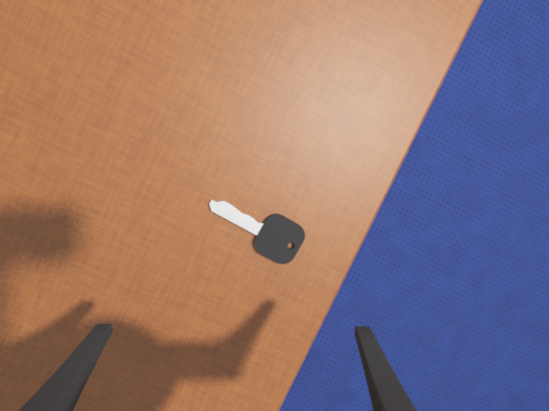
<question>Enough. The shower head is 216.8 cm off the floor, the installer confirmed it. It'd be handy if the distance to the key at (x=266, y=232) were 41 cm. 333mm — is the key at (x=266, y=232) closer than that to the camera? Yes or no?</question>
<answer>Yes.</answer>
